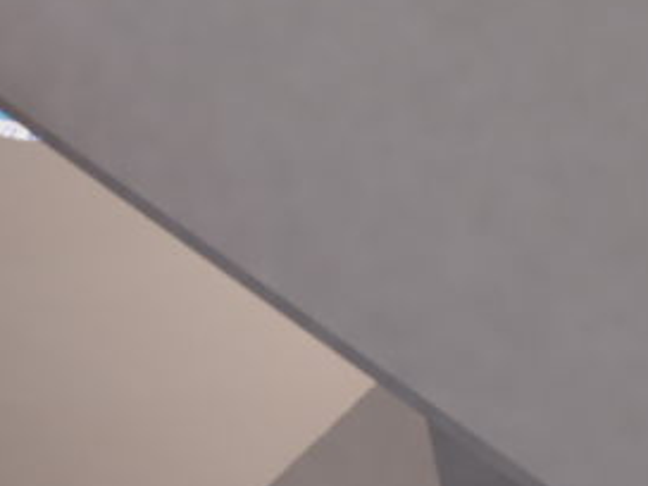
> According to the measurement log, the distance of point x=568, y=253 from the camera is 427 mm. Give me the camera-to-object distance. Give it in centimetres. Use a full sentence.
Relative to the camera, point x=568, y=253 sits at a depth of 42.7 centimetres.
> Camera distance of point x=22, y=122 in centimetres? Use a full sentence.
Seen from the camera, point x=22, y=122 lies at a depth of 61.9 centimetres.
